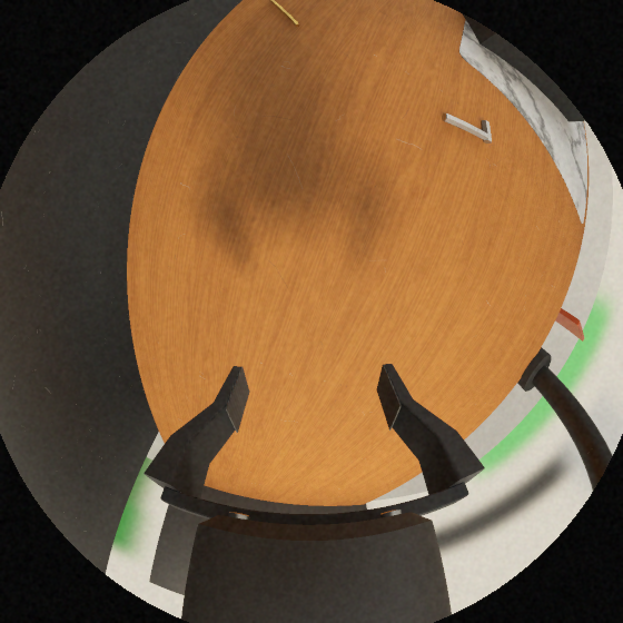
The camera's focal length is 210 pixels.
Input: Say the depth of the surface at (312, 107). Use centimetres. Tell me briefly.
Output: Roughly 10.1 centimeters.
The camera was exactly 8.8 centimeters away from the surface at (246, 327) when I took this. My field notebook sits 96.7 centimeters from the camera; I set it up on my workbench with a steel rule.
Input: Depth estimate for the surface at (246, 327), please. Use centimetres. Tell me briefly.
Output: Depth: 8.8 centimeters.
